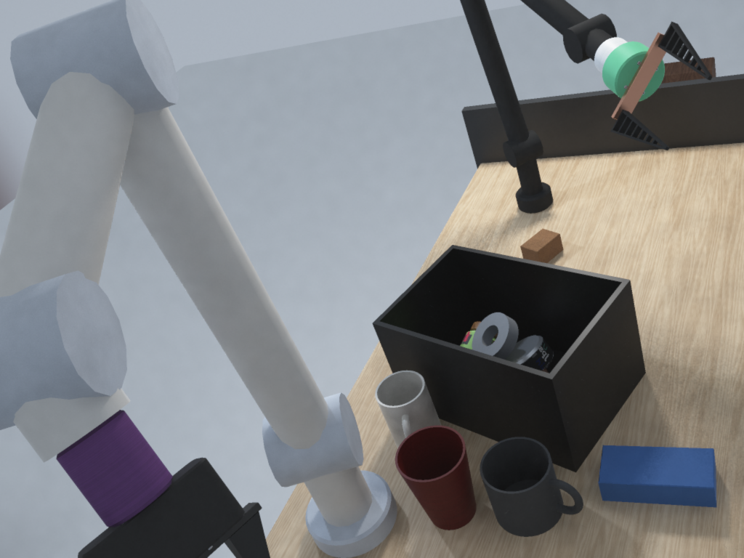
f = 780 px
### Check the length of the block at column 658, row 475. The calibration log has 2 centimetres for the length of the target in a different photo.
approx. 13.1 centimetres

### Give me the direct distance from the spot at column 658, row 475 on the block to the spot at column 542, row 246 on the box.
approx. 53.8 centimetres

